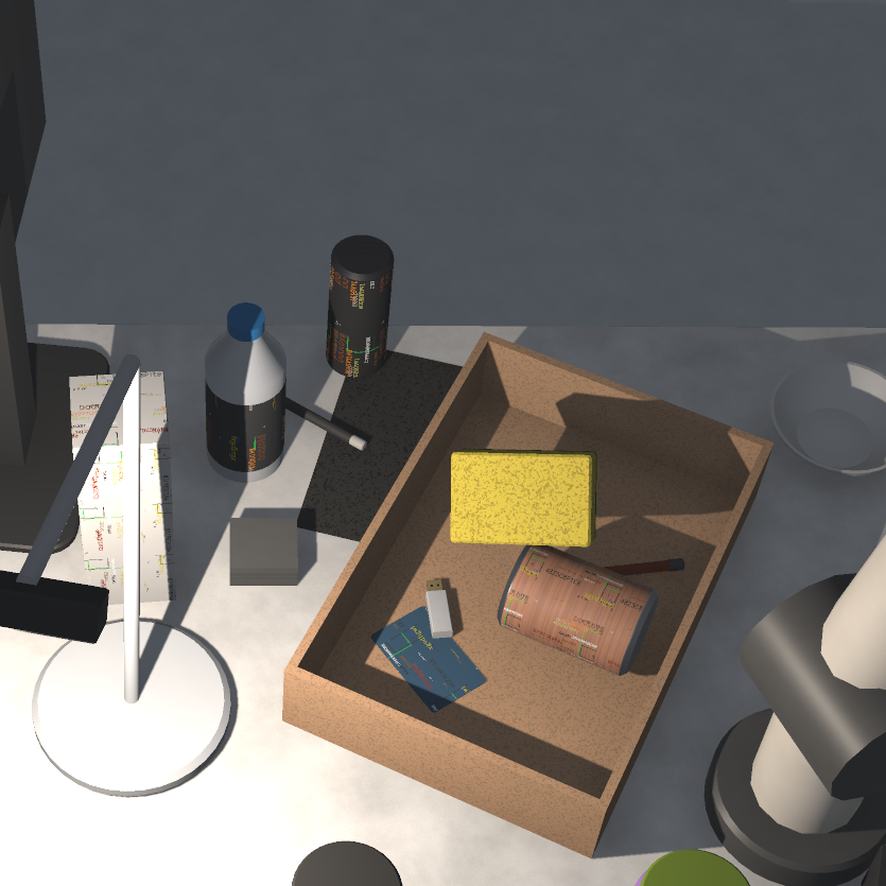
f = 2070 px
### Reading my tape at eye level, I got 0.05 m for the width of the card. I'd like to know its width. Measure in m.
0.05 m, going by the figure you gave.

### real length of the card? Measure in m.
0.08 m end to end.

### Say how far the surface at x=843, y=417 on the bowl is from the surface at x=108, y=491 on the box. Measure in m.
Straight line: 0.65 m.

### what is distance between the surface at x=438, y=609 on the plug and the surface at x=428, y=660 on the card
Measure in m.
I get 0.04 m.

